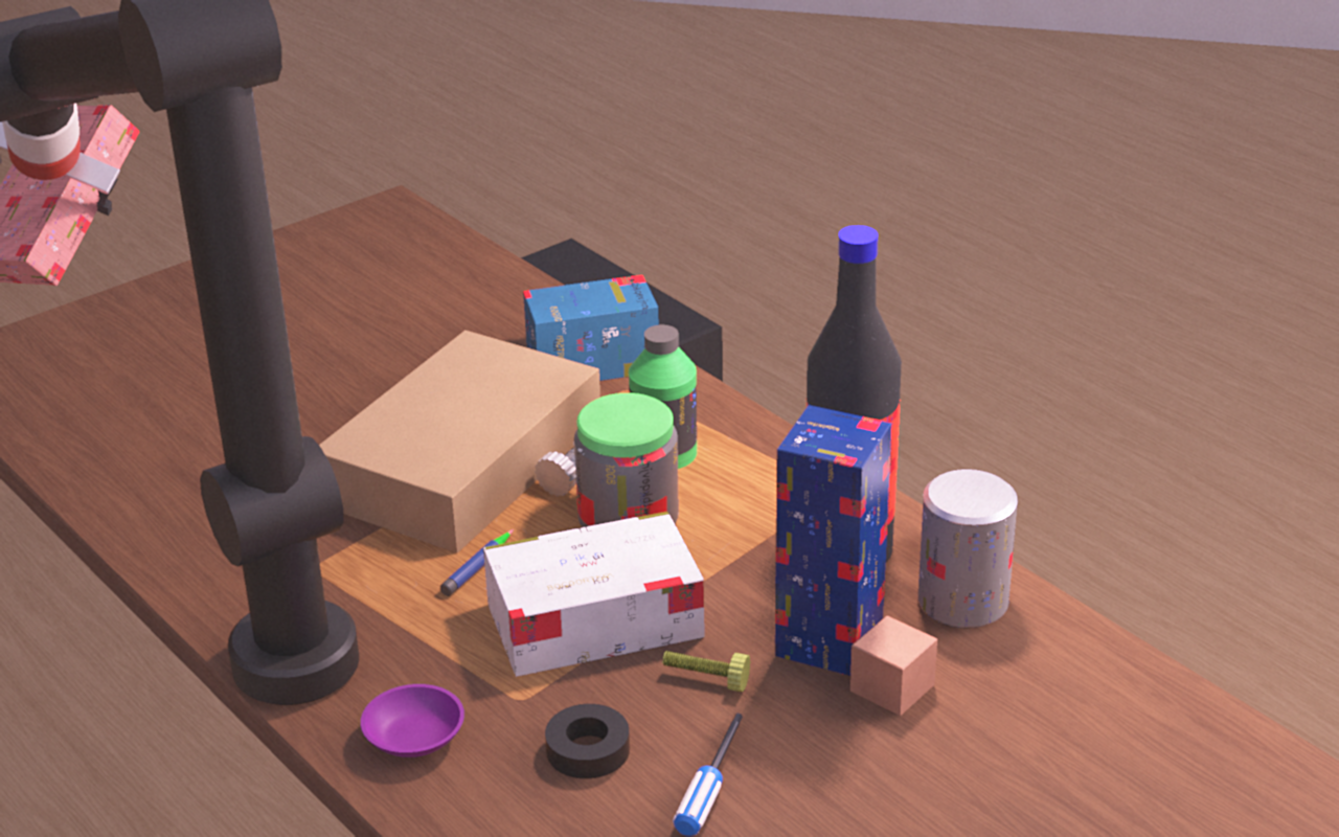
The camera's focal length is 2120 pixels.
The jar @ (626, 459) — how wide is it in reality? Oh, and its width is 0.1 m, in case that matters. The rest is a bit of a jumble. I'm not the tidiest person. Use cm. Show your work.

Real size ≈ 10.0 cm, as given
So the width is 10.0 cm.
